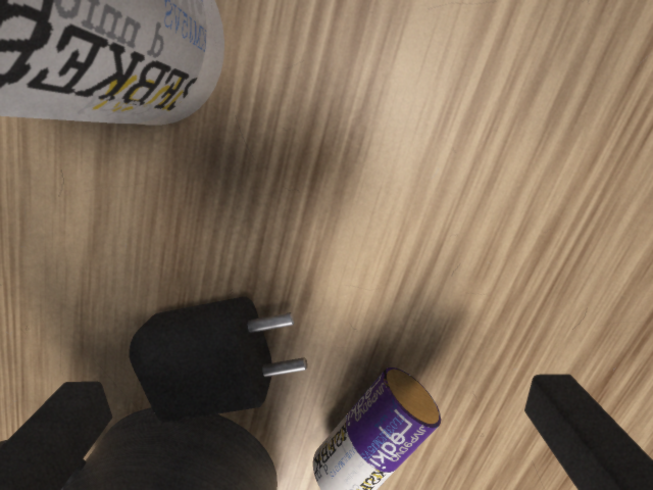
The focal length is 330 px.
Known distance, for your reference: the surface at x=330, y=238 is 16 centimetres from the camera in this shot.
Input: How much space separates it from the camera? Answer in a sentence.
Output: The scene depth at the surface at x=330, y=238 is 16 centimetres.
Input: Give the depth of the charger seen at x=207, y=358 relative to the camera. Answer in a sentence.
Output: Measured from the camera, the charger seen at x=207, y=358 is 14 centimetres away.
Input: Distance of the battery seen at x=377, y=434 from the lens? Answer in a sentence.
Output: The battery seen at x=377, y=434 has a depth from the camera of 16 centimetres.
